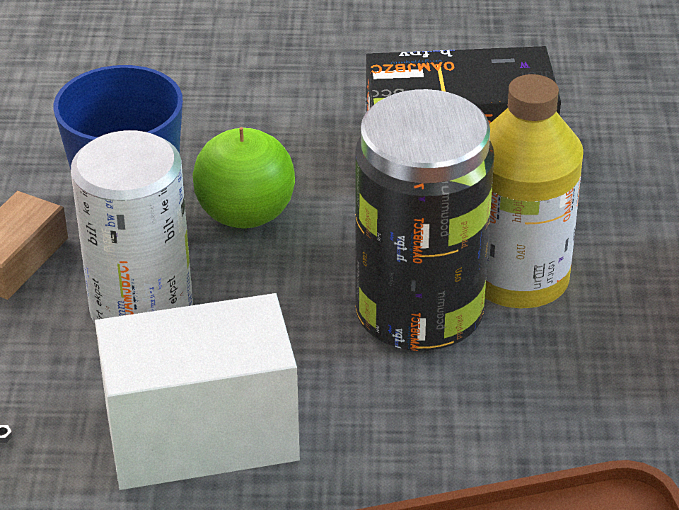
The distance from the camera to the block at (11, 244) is 1133 mm.
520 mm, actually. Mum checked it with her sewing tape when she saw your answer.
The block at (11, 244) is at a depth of 520 mm.
